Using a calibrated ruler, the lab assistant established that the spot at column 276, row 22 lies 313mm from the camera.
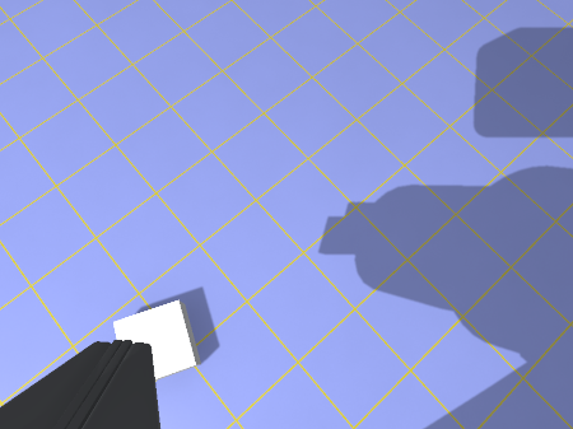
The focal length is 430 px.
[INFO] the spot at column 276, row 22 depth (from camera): 313mm
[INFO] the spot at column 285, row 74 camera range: 299mm
